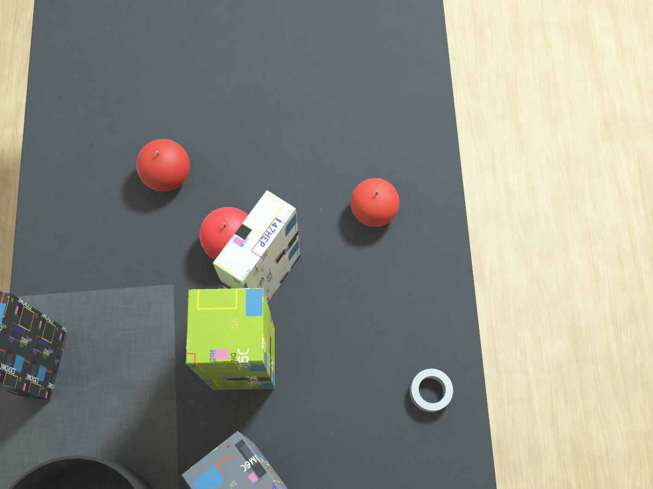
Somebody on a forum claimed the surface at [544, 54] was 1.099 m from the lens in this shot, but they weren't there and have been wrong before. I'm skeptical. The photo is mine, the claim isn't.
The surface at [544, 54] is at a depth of 1.753 m.
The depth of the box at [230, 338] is 0.738 m.
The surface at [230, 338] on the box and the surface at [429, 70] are 0.515 m apart.
